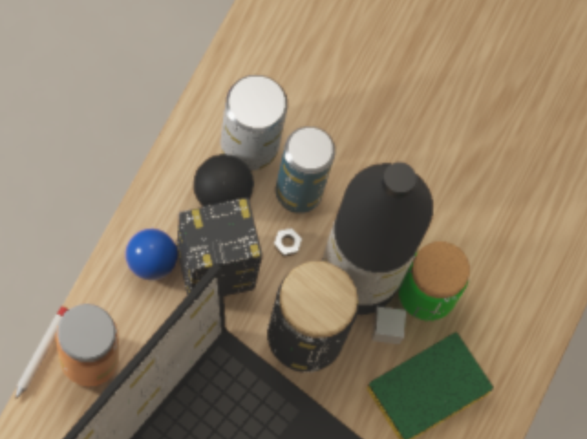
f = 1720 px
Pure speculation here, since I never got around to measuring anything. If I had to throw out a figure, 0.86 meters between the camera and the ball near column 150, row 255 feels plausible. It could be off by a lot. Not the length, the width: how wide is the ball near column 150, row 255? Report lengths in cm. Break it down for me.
Depth: about 183.6 cm
Endpoints: (127, 254), (176, 254)
Size in pixels = 176 - 127 = 49 px
Actual size = depth * size in pixels / focal length = 183.6 * 49 / 1720 = 5.2 cm
